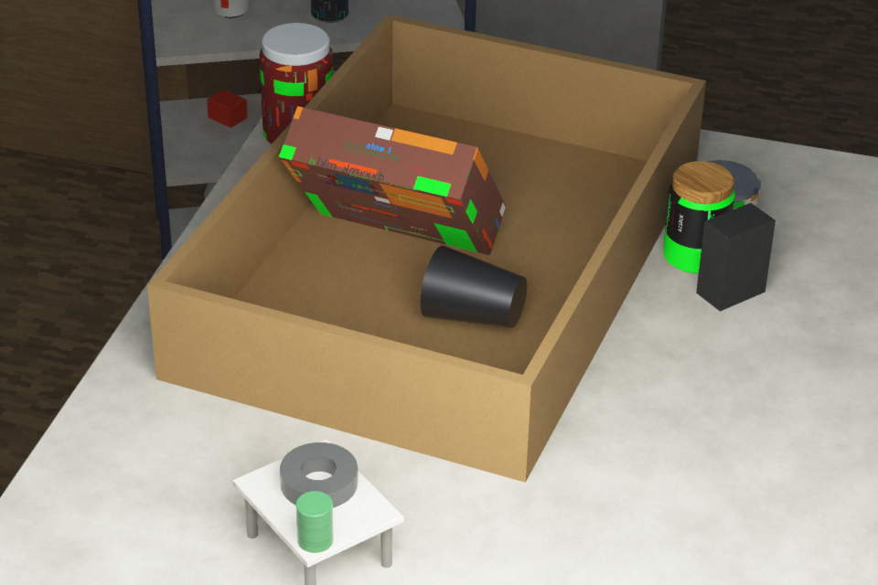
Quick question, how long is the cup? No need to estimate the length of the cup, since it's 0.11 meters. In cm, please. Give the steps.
Actual size ≈ 11.0 cm (from the question)
There's nothing to calculate: the length is 11.0 cm.
